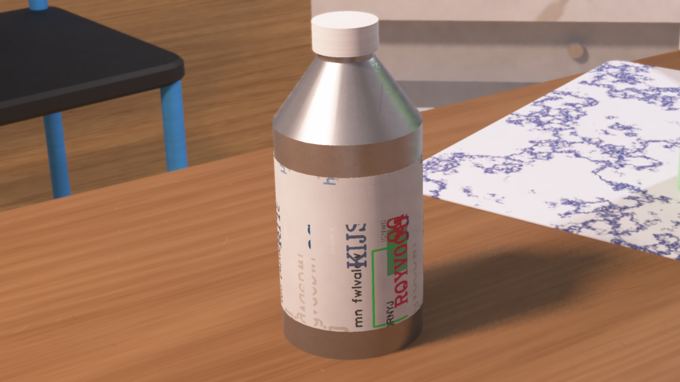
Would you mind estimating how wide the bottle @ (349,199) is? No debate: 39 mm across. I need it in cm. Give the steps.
Physical size = 3.9 cm (your figure)
No estimate is needed, so the answer is 3.9 cm.
